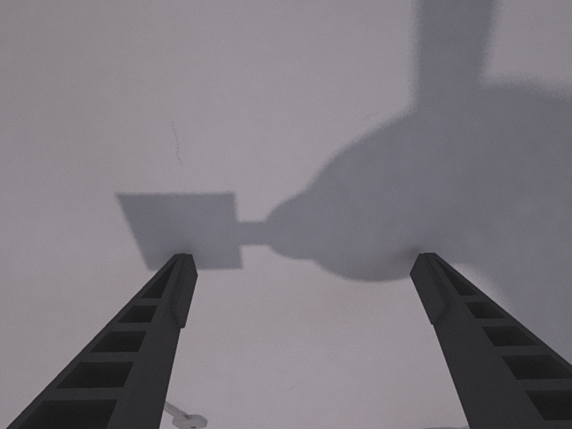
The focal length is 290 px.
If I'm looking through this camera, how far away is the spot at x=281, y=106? 6.7 cm.
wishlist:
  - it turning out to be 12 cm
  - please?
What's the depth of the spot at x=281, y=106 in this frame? 6.7 cm.
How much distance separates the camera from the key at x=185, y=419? 19.6 cm.
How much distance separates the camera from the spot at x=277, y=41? 5.8 cm.
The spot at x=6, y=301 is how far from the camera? 10.9 cm.
